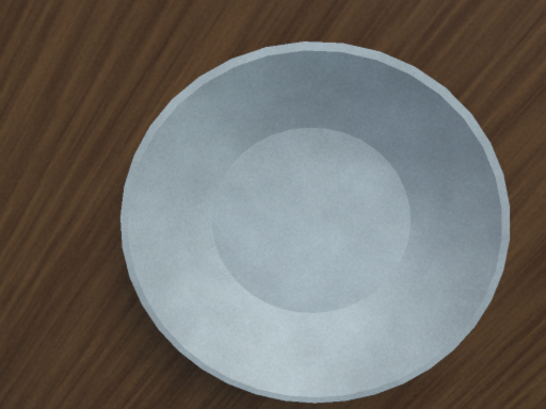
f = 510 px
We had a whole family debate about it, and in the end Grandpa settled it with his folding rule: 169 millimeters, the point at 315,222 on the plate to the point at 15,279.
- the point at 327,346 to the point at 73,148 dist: 165 millimeters.
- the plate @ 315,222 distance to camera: 252 millimeters.
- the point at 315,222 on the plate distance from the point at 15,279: 169 millimeters.
